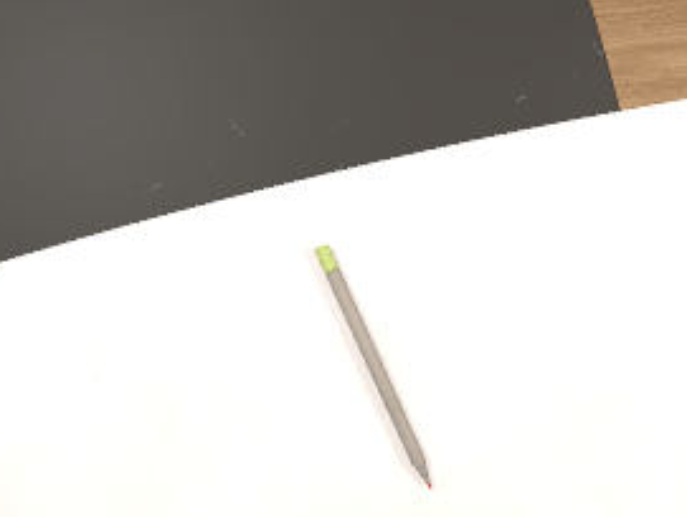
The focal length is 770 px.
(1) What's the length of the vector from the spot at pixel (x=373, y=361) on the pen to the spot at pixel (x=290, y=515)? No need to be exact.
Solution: About 4 inches
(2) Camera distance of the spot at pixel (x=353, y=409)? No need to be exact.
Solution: About 15 inches
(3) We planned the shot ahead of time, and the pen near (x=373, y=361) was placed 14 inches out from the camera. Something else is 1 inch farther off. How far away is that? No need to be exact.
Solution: 15 inches
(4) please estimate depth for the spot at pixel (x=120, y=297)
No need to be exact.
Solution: About 14 inches
